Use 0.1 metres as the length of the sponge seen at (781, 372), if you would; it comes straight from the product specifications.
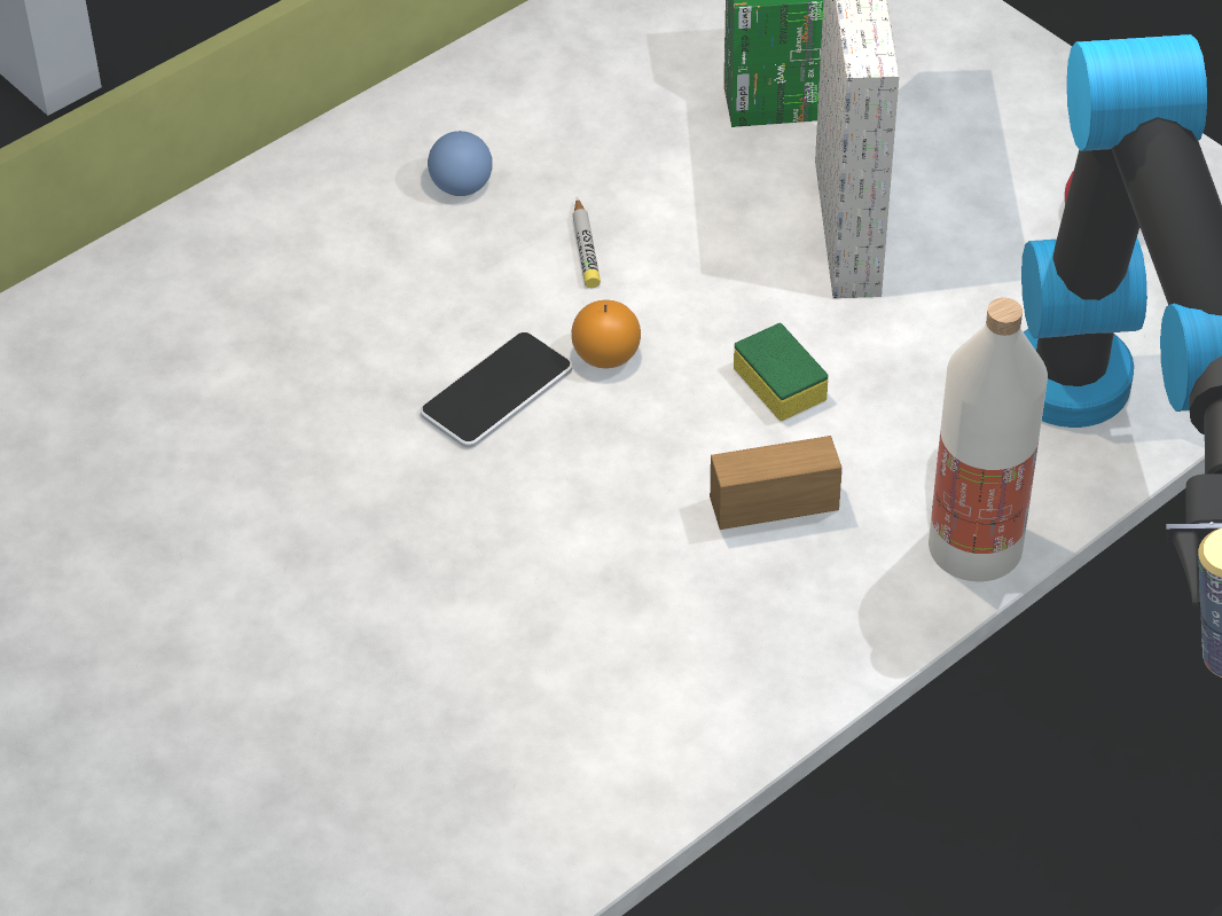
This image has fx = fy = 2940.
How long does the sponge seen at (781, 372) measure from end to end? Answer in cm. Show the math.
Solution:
Actual size = 10.0 cm (from the question)
Answer: 10.0 cm
